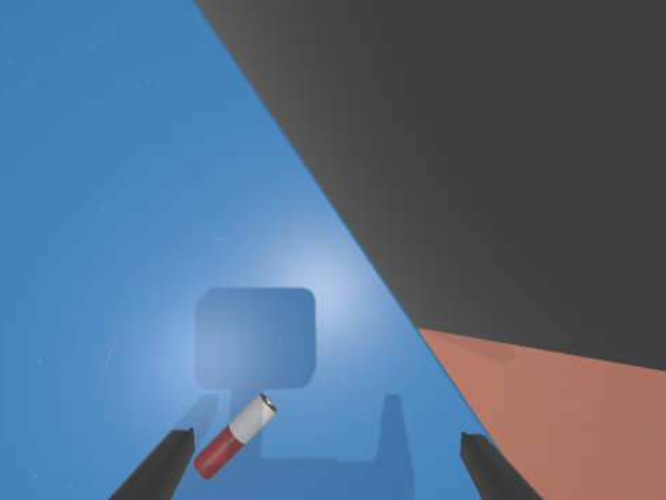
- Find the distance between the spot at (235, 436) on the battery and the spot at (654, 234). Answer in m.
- Approximately 0.302 m.
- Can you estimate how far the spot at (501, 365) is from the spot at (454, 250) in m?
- I get 0.657 m.
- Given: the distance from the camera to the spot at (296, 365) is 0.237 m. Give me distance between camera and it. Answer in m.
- According to the information above, 0.237 m.
